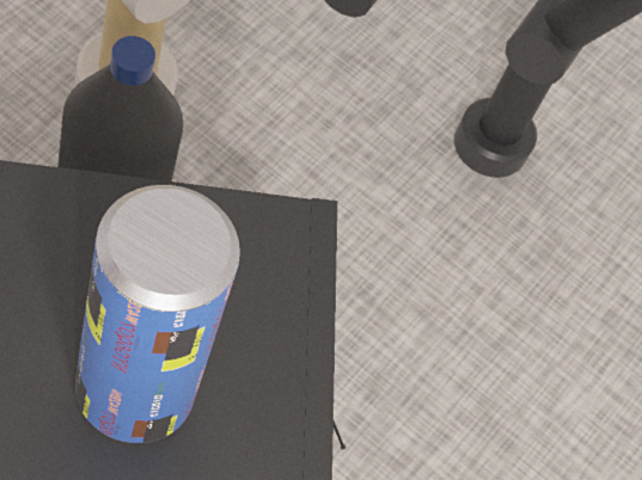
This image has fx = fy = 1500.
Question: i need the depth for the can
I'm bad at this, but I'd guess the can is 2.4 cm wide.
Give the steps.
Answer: True size ≈ 5.0 cm
Opposite edges: (88, 294), (215, 334)
Size in the image = sqrt((215 - 88)^2 + (334 - 294)^2) = 133 px
Distance = focal length * true size / size in the image = 1500 * 5.0 / 133 = 56.4 cm
